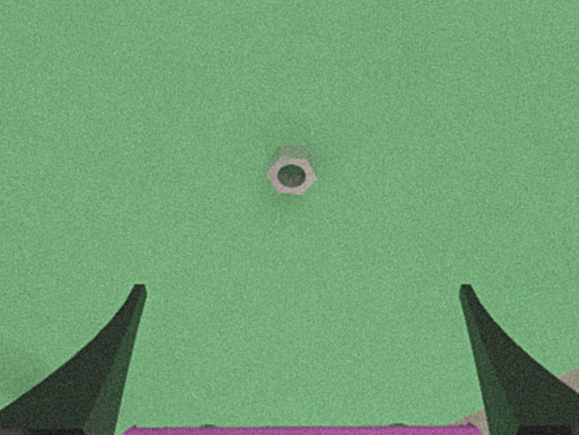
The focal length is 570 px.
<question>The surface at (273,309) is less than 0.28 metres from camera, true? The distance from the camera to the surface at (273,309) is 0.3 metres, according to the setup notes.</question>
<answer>No.</answer>
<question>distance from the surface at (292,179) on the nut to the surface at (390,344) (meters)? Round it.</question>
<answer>0.13 metres.</answer>
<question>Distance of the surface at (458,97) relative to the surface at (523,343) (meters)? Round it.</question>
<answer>0.17 metres.</answer>
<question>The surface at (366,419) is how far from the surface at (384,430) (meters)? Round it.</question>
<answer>0.28 metres.</answer>
